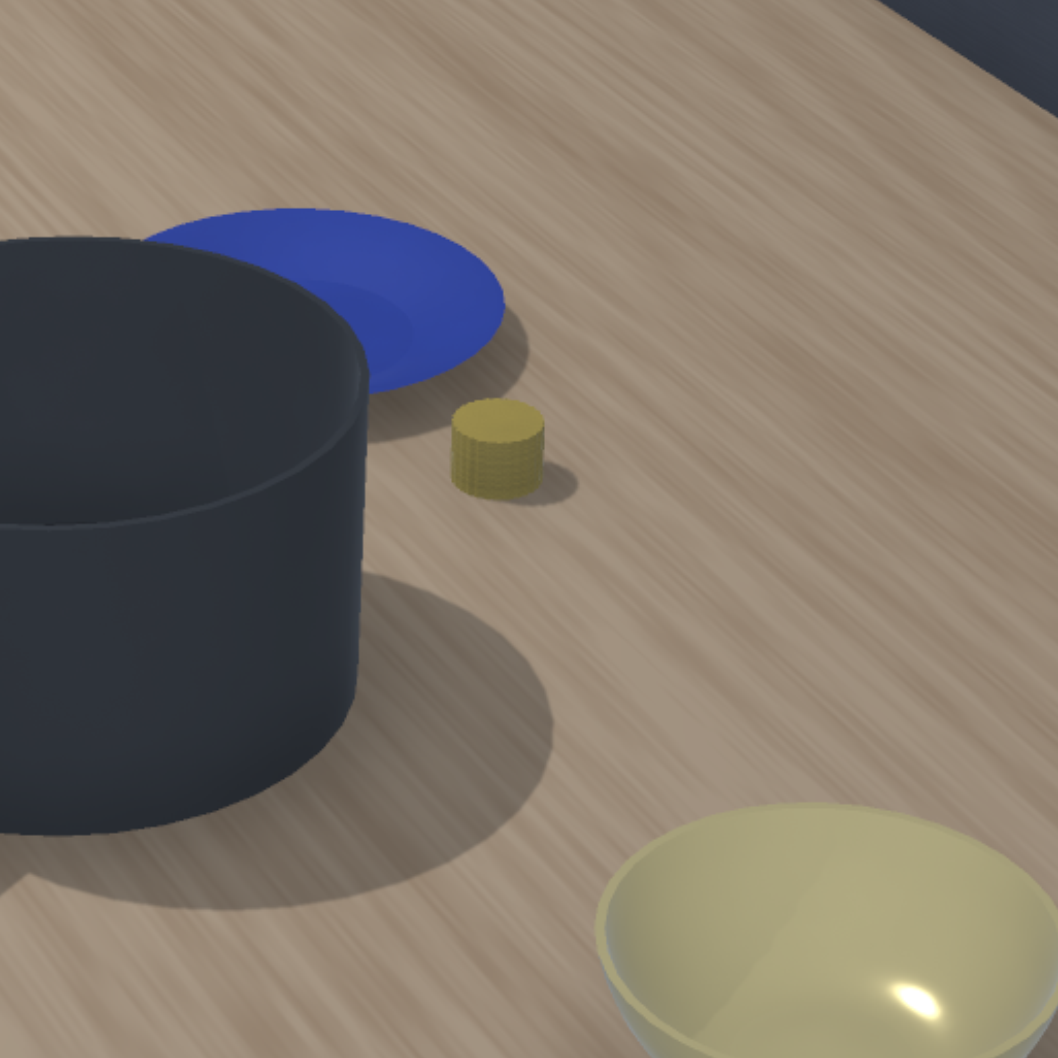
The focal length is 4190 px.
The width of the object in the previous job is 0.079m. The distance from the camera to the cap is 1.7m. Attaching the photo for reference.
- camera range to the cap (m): 1.7
